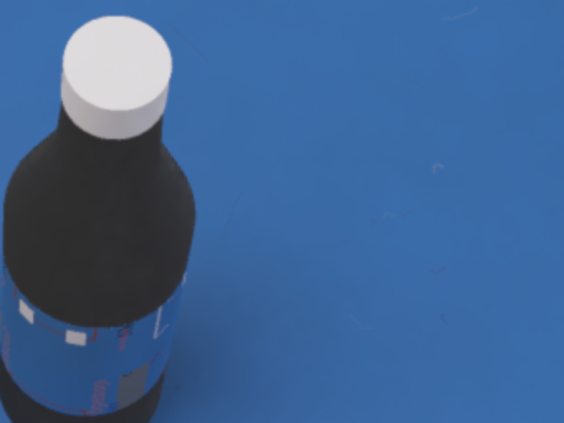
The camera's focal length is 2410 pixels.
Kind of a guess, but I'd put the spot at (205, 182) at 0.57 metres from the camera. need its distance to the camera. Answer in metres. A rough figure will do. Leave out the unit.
0.91
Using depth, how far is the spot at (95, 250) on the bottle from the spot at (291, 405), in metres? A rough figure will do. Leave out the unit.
0.18
